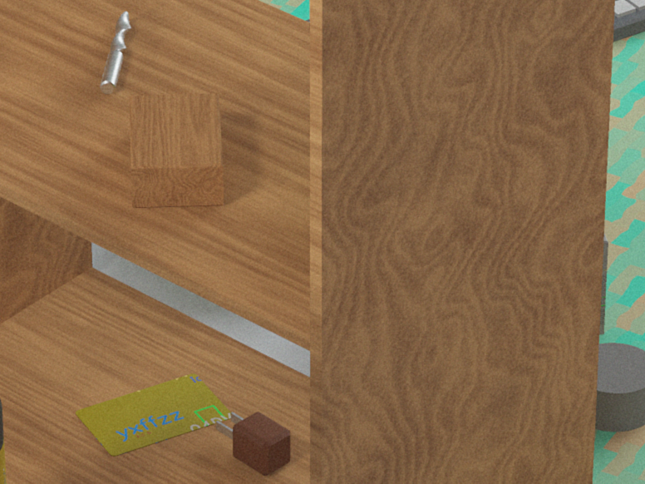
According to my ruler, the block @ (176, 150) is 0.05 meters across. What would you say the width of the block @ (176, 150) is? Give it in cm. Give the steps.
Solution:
True span = 5.0 cm, as given
So the width is 5.0 cm.
